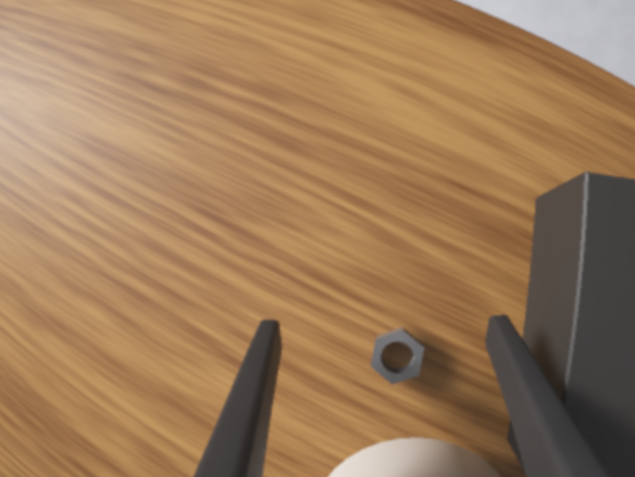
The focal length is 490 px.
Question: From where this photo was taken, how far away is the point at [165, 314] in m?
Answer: Around 0.212 metres

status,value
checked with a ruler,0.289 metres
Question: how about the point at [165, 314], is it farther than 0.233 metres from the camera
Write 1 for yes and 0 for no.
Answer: 1

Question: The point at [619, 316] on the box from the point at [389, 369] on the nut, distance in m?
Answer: Around 0.126 metres

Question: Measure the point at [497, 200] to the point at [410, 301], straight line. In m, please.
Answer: Around 0.074 metres

